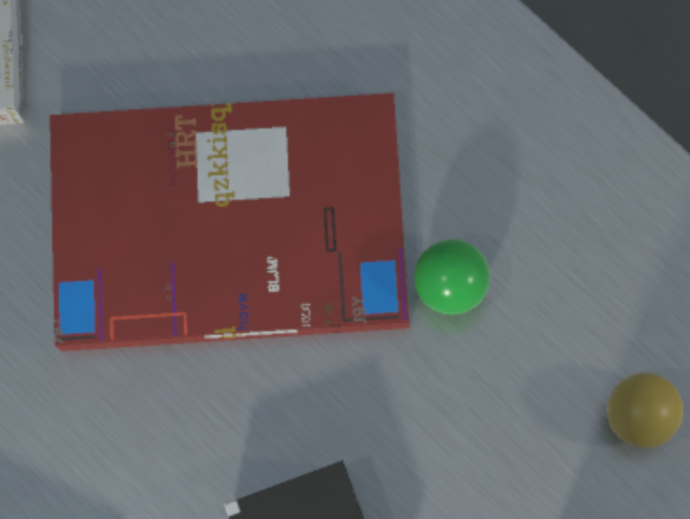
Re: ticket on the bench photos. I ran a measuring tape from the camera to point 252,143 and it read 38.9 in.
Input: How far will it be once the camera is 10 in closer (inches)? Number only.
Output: 28.9
